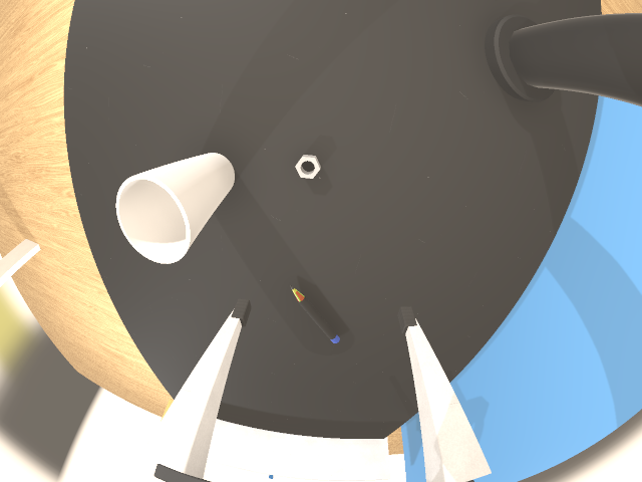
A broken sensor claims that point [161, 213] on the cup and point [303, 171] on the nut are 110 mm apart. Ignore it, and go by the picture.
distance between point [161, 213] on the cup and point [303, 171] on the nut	131 mm
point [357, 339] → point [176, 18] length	454 mm
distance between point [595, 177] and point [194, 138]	538 mm
